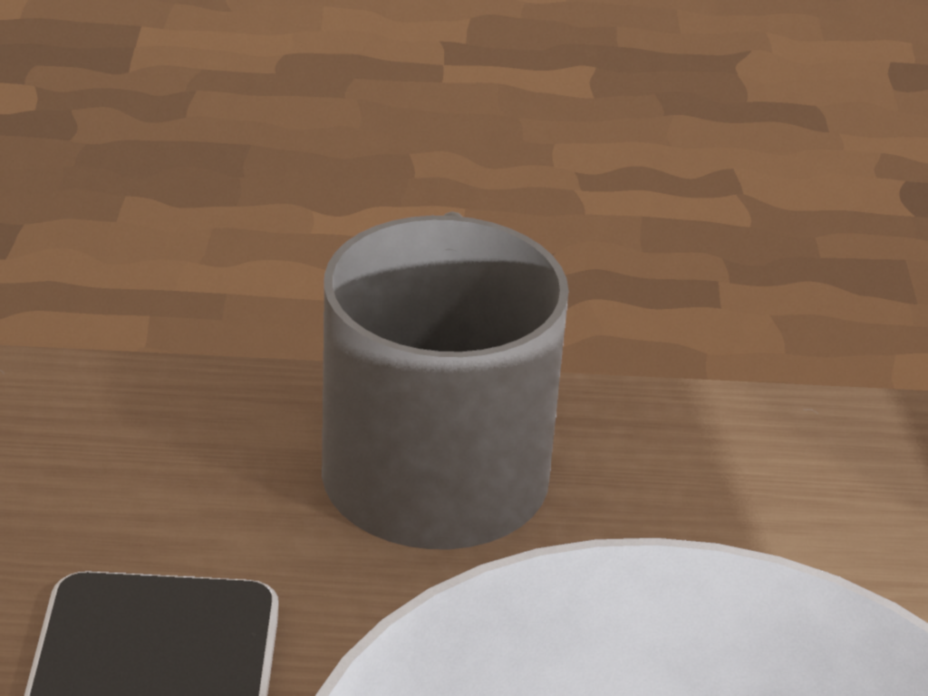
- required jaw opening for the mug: 8.4 cm
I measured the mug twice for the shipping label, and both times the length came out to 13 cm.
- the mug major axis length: 13 cm
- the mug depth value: 72.9 cm
